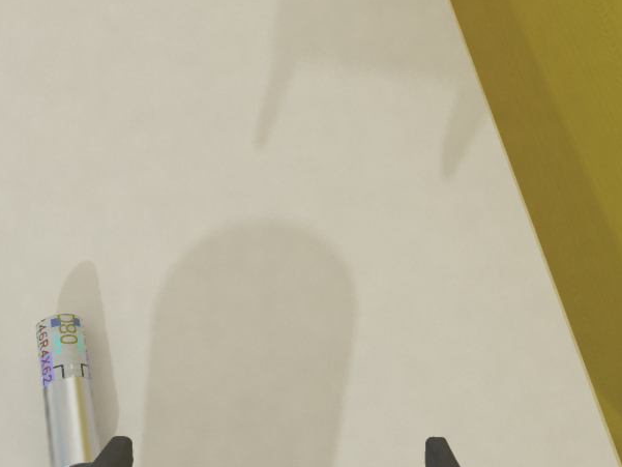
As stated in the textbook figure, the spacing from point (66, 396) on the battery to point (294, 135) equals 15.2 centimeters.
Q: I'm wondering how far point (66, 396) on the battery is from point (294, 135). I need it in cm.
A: Straight line: 15.2 centimeters.
